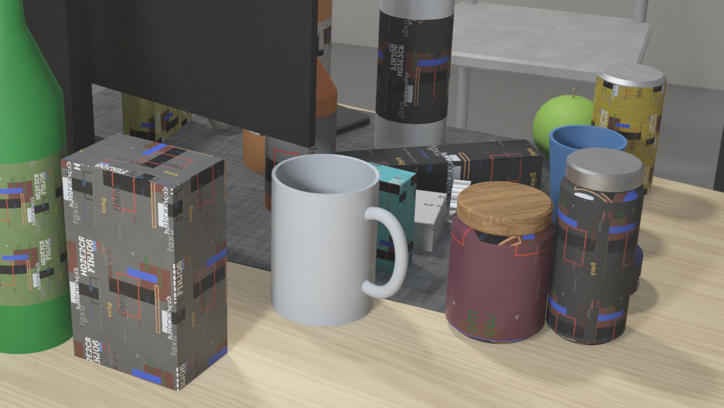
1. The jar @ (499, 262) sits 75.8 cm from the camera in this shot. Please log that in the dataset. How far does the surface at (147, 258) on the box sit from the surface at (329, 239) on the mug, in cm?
Around 13 cm.
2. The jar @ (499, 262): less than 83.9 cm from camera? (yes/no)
Yes.
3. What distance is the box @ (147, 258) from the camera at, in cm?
Around 69.7 cm.
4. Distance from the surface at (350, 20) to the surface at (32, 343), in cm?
Around 274 cm.
